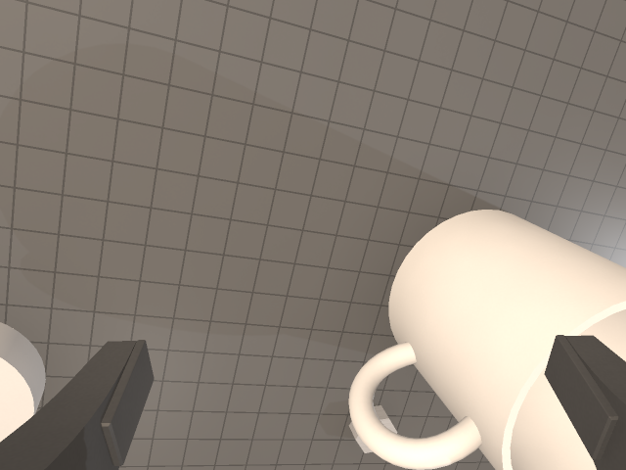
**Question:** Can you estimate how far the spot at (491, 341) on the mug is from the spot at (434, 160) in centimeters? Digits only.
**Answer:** 8.4

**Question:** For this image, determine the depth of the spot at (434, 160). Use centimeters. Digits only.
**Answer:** 21.4

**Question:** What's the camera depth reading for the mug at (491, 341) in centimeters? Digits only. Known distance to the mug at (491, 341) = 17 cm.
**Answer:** 17

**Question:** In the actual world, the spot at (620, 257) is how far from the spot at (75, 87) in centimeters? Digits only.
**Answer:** 27.4

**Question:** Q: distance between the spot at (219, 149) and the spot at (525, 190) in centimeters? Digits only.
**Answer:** 14.6

